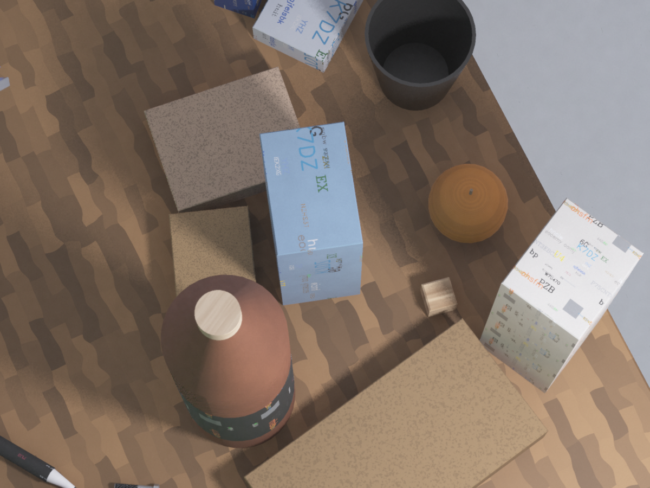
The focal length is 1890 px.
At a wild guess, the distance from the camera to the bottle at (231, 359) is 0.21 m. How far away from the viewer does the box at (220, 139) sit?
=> 1.55 m, roughly.
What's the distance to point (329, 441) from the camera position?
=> Point (329, 441) sits about 1.48 m away.
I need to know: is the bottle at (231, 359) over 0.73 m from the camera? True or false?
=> true
